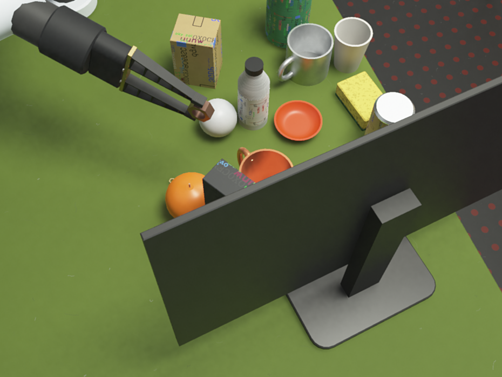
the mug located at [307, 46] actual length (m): 0.112
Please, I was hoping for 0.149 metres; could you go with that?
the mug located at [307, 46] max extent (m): 0.112
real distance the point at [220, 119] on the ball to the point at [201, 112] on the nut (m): 0.145
